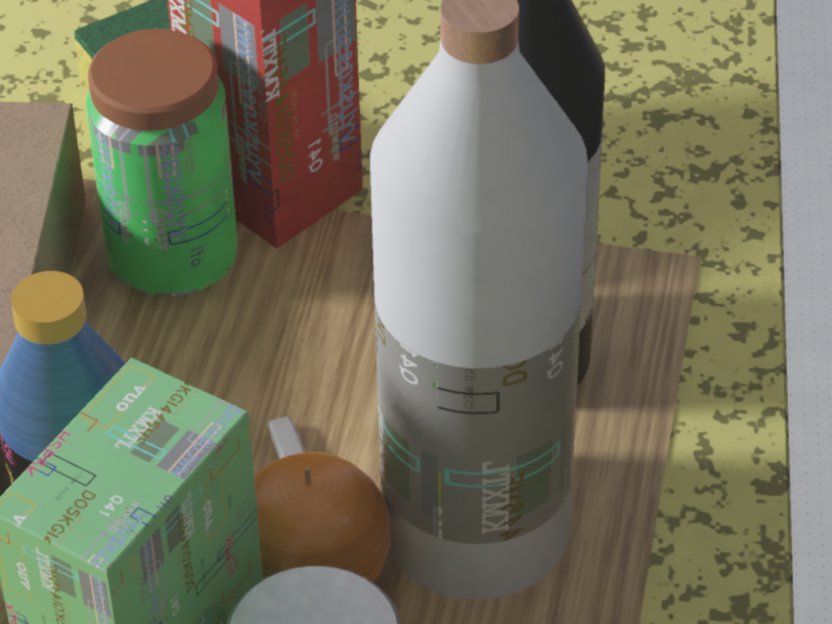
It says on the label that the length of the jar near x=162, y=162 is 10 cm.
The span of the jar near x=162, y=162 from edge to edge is 5 cm.
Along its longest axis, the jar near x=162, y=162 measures 10 cm.
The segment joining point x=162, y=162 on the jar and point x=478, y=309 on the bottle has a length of 19 cm.
